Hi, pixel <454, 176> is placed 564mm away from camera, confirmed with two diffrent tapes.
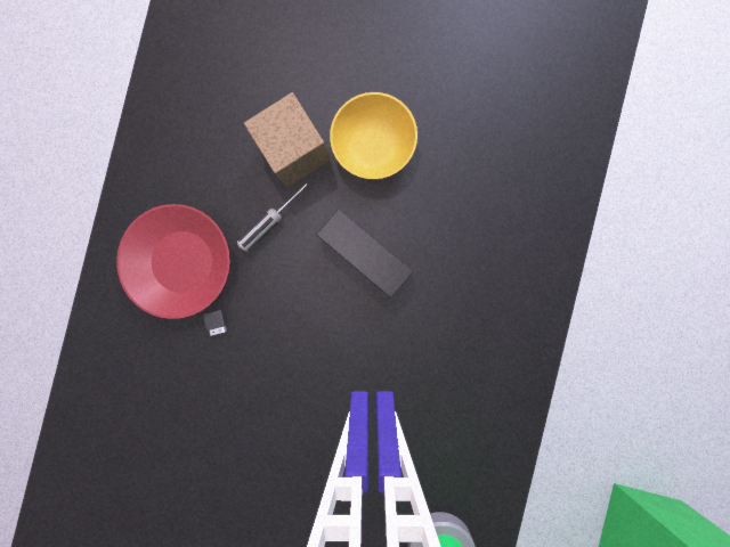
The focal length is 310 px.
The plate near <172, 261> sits 570mm from the camera.
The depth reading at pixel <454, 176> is 564mm.
